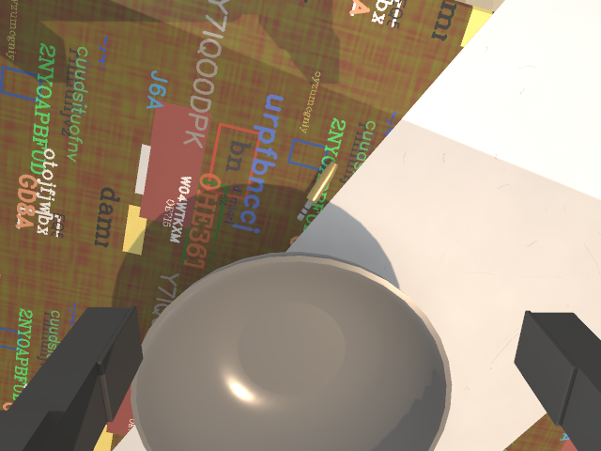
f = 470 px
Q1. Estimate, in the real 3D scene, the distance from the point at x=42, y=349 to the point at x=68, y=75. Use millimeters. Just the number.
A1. 175

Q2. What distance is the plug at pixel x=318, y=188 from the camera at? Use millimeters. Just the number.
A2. 272

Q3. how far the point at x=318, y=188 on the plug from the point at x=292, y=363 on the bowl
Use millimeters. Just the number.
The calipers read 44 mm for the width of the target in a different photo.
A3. 119

